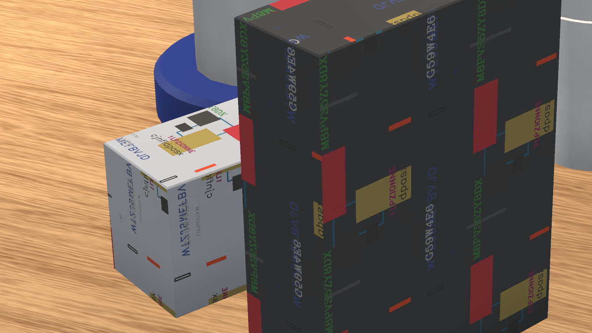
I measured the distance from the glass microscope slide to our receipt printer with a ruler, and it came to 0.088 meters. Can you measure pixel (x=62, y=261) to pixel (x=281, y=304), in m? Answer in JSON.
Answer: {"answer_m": 0.206}
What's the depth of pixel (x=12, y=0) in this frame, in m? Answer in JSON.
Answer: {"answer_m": 1.41}
